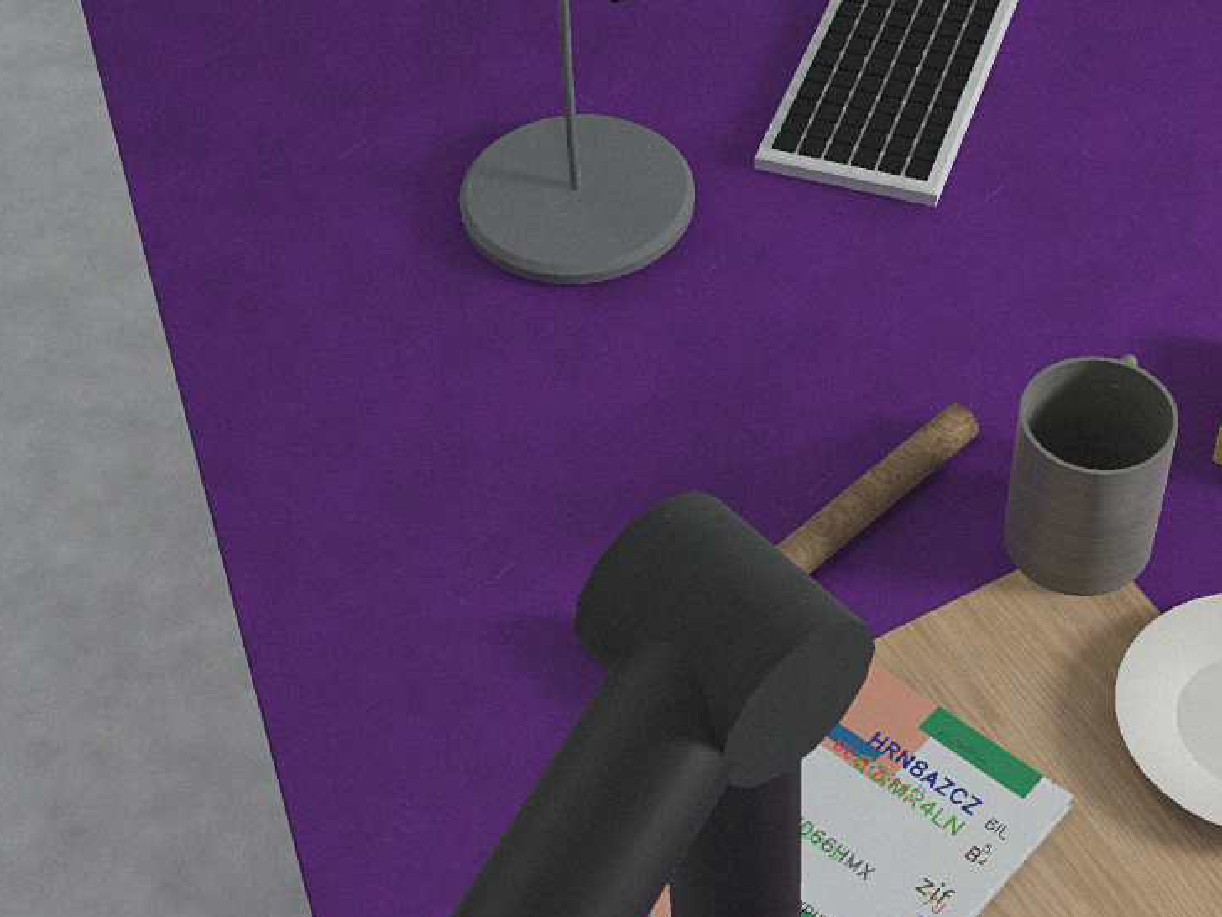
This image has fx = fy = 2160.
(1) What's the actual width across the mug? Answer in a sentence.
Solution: My estimate is 0.3 ft.
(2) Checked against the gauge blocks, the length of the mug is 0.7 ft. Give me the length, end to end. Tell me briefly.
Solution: According to the information above, 0.7 ft.
